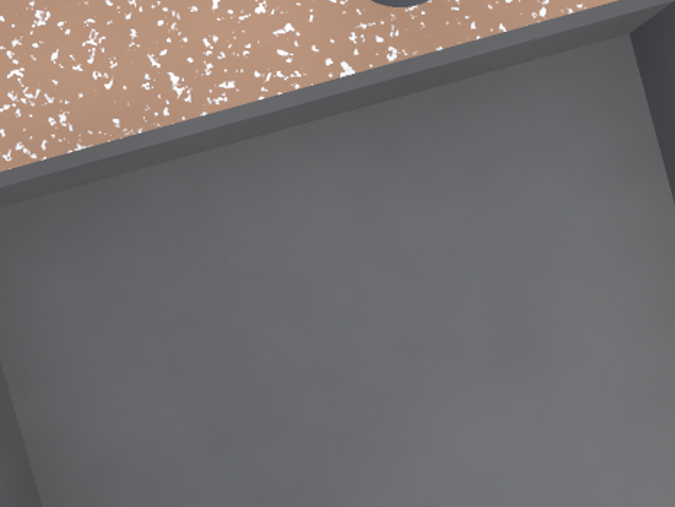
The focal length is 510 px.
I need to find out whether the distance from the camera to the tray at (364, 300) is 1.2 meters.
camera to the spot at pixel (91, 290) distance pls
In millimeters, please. about 197 mm
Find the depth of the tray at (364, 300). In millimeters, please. about 197 mm
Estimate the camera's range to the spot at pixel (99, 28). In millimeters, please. about 198 mm
